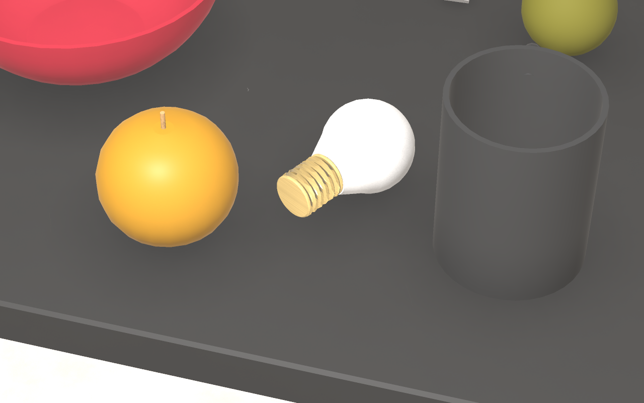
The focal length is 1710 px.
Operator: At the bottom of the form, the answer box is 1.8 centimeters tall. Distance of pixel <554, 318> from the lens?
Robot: Roughly 87.2 centimeters from the viewpoint.
